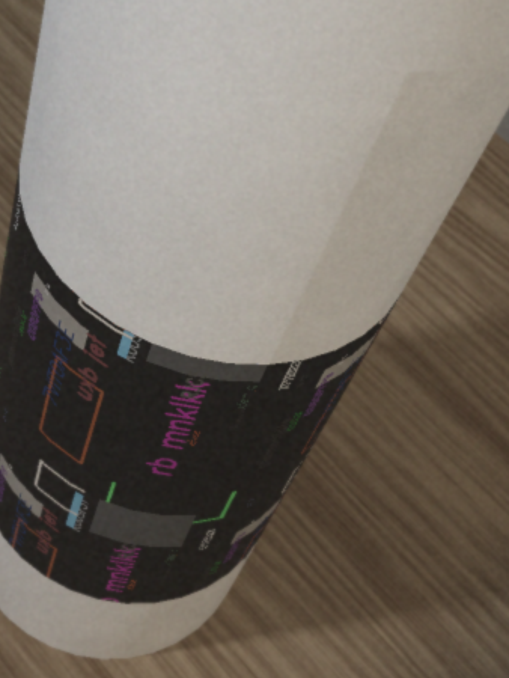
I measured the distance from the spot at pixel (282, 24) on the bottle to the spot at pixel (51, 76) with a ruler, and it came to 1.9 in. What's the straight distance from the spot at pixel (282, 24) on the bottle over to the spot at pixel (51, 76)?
1.9 in
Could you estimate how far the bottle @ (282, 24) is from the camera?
Depth: 5.3 in.
